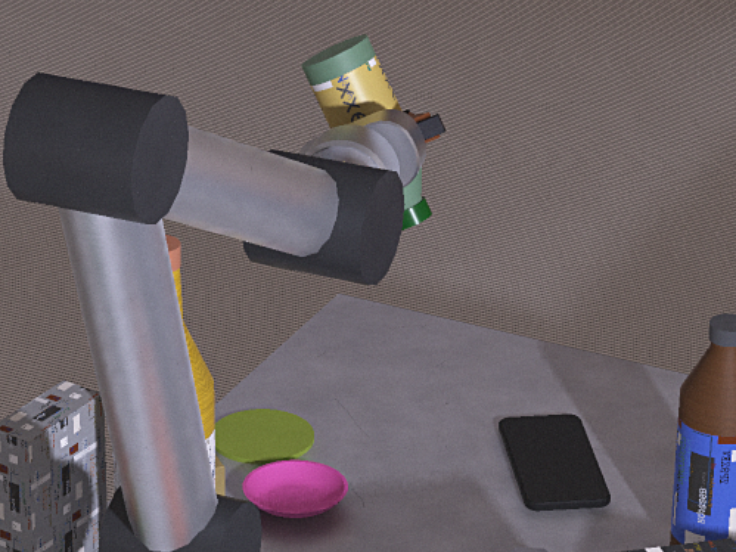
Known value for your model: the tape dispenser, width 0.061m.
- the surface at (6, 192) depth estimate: 5m.
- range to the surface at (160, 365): 2m.
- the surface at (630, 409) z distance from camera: 2.8m.
